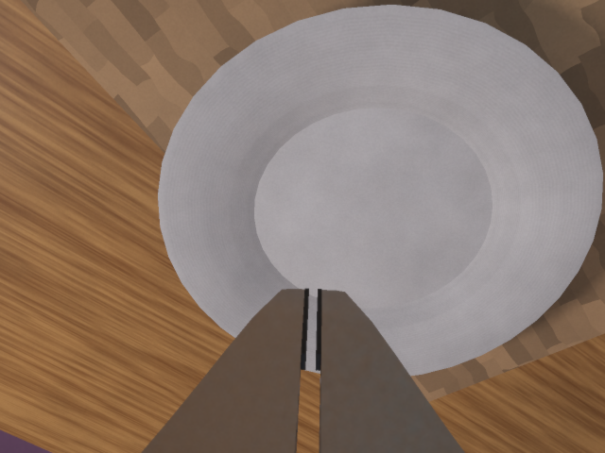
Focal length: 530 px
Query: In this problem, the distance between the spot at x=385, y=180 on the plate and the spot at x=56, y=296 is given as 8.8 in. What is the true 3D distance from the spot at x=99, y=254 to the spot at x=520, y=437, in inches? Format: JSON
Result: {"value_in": 12.8}
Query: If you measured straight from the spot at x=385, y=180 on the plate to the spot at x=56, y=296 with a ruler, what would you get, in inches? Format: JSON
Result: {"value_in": 8.8}
